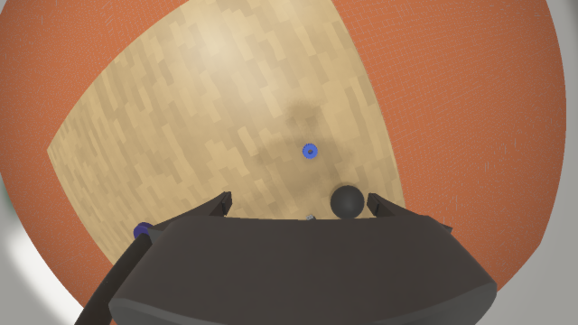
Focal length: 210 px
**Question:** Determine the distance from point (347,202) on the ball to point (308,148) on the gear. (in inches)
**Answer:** 4.7

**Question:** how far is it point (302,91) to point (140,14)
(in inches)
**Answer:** 47.2

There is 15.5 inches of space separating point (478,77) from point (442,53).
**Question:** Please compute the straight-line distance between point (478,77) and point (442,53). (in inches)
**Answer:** 15.5

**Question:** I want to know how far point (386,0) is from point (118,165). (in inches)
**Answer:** 53.5

